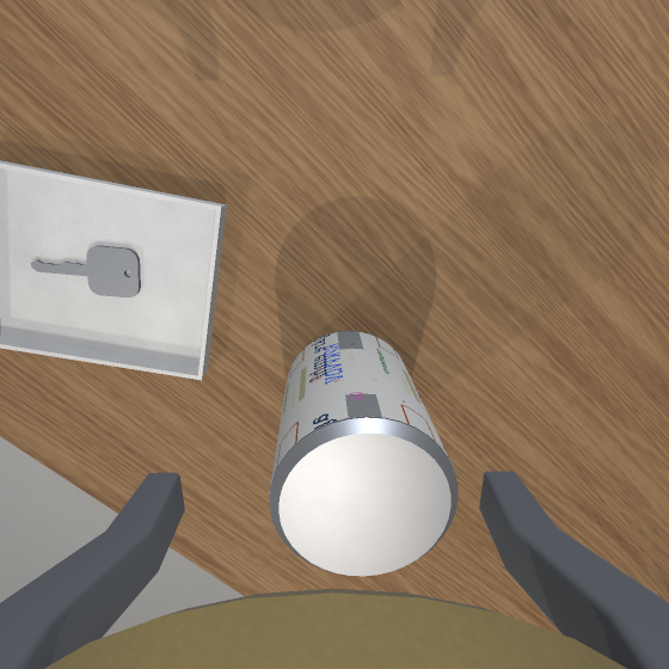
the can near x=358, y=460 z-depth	16.7 centimeters
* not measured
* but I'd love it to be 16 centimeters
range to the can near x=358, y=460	16.7 centimeters
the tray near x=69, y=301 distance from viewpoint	25.2 centimeters
